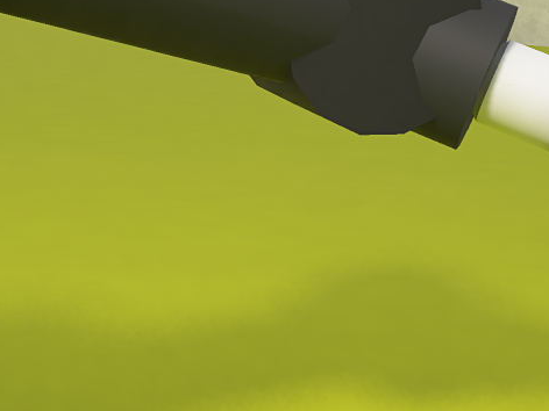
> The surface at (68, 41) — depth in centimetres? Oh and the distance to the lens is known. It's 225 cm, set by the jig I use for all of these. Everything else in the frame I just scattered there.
225
